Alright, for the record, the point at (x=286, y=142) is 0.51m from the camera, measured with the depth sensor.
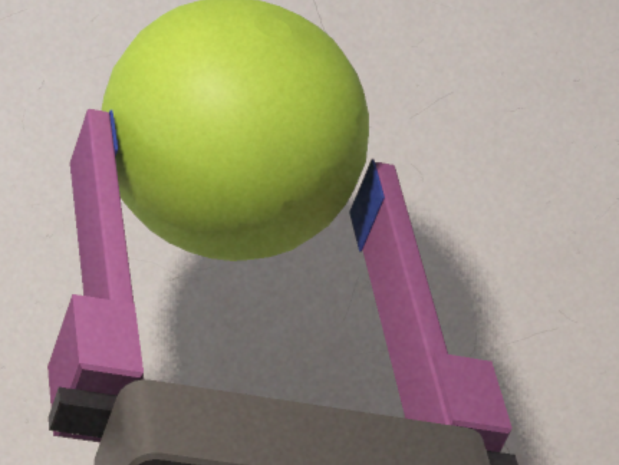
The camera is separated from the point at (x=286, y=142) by 0.51m.
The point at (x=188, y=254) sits 0.622m from the camera.
